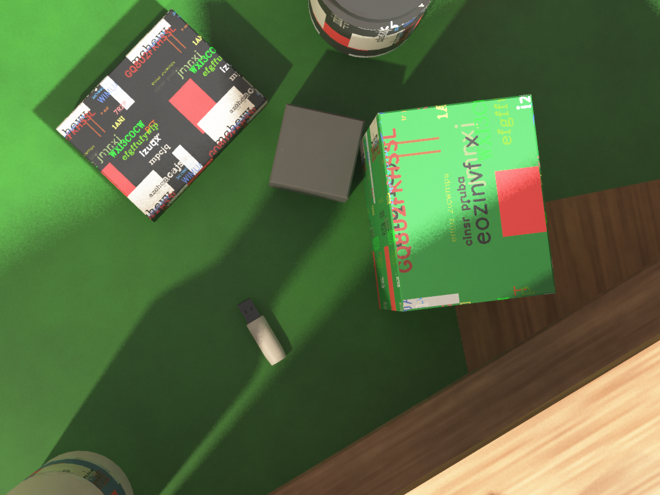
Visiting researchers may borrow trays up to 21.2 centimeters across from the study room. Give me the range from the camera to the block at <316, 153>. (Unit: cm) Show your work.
Physical size ≈ 4.2 cm
Edge pixels: (277, 144), (355, 161)
Size in pixels = √((355 − 277)² + (161 − 144)²) = 80 px
Focal length ≈ 1780 px
Depth = focal length × physical size / size in pixels = 1780 × 4.2 / 80 = 93.5 cm
